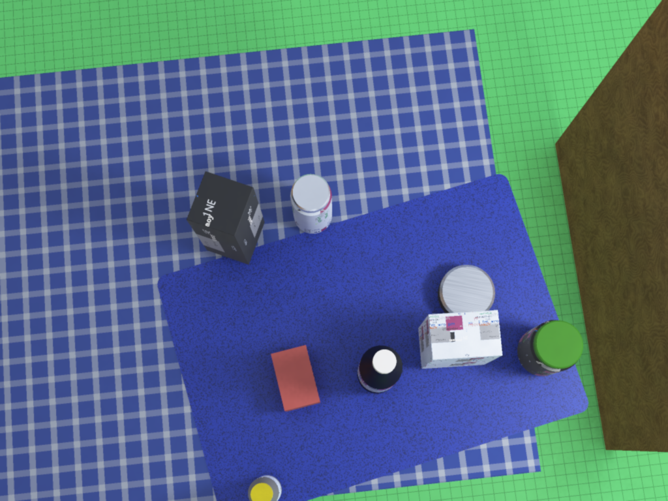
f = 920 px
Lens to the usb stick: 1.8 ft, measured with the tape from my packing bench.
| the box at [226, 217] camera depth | 4.1 ft. |
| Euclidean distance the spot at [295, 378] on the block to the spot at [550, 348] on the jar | 1.2 ft. |
